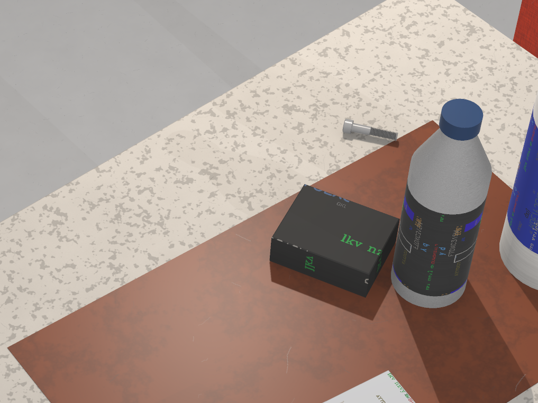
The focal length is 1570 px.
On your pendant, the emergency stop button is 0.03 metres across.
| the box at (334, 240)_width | 0.09 metres |
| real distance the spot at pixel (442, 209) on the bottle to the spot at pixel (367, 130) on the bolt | 0.22 metres |
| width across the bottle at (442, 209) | 0.06 metres |
